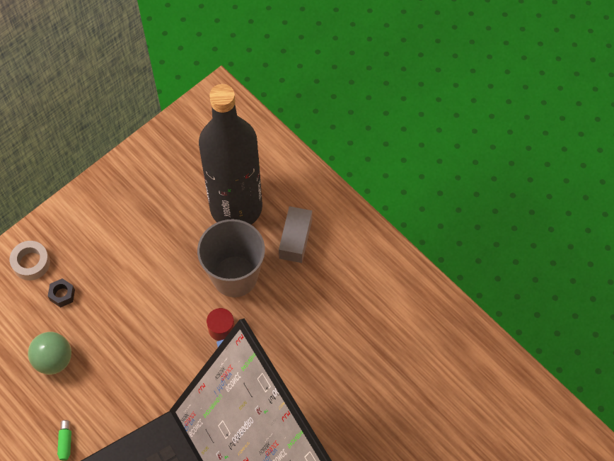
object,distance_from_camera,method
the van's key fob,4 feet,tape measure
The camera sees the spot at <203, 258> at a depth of 5 feet.
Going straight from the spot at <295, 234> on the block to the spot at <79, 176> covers 1 foot.
